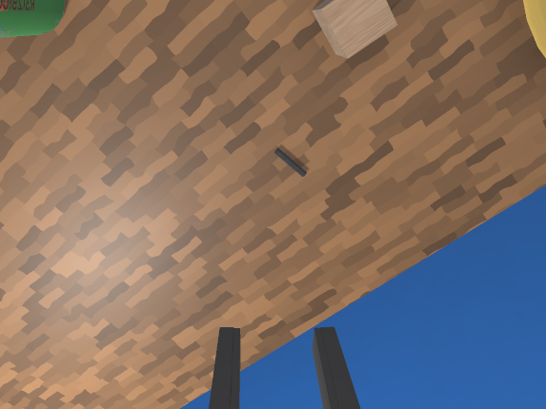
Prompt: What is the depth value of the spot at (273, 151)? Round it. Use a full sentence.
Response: Along the camera's viewing axis, the spot at (273, 151) is 34 centimeters out.

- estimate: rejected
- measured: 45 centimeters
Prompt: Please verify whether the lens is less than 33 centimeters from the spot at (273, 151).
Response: No.

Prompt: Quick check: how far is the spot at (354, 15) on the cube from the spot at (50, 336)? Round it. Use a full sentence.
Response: The direct distance between the spot at (354, 15) on the cube and the spot at (50, 336) works out to 59 centimeters.

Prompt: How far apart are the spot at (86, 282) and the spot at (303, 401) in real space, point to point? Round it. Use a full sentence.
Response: The Euclidean distance from the spot at (86, 282) to the spot at (303, 401) measures 67 centimeters.

